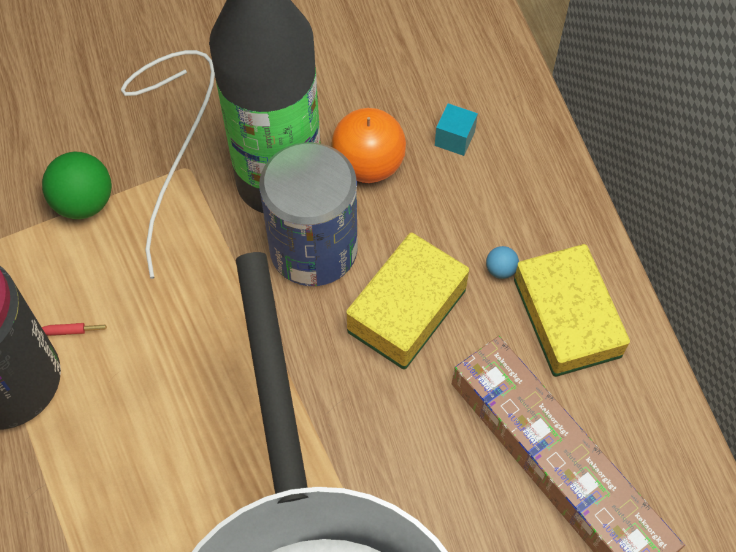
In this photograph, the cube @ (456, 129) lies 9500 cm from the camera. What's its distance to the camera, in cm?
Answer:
Roughly 97 cm. The 9500 cm figure must have the wrong number or unit.
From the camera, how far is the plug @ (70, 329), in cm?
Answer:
90.3 cm.
